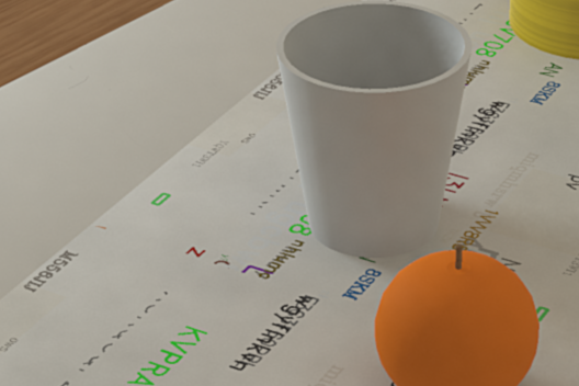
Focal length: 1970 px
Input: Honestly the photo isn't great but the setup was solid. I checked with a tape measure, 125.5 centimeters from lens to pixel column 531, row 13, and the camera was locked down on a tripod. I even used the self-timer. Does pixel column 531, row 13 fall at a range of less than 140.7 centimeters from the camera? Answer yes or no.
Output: Yes
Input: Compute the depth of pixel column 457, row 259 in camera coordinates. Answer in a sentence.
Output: In camera coordinates, pixel column 457, row 259 has a depth of 92.1 centimeters.
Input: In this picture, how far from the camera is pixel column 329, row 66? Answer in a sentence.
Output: The camera sees pixel column 329, row 66 at a depth of 108.4 centimeters.
